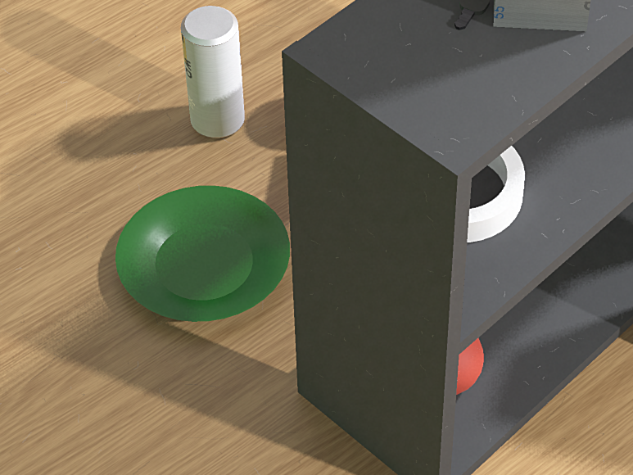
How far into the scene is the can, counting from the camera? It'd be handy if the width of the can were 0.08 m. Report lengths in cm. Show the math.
True size ≈ 5.1 cm
Opposite edges: (186, 74), (241, 69)
Size in pixels = √((241 − 186)² + (74 − 69)²) = 55 px
Focal length ≈ 1790 px
Depth = focal length × true size / size in pixels = 1790 × 5.1 / 55 = 166.0 cm
